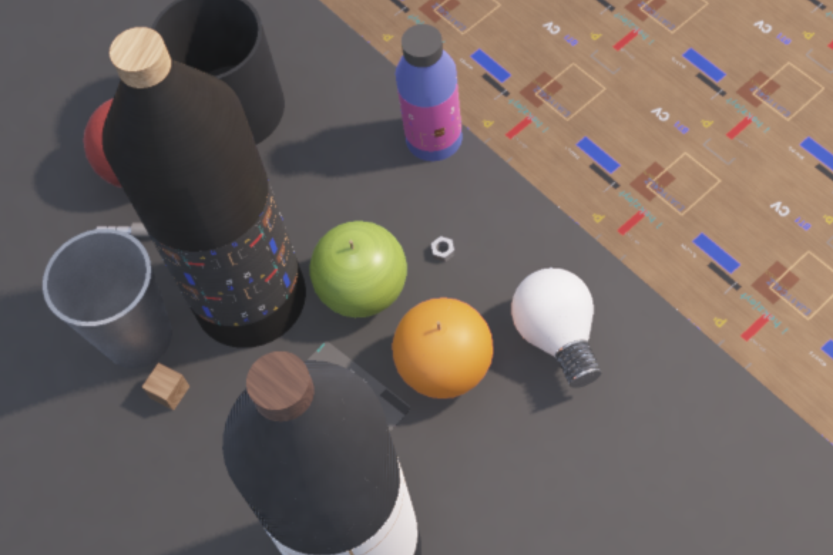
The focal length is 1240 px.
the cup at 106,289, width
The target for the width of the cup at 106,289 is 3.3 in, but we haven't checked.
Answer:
about 4.3 in
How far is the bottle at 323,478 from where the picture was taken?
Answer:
about 24.7 in
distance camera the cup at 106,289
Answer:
about 36.7 in
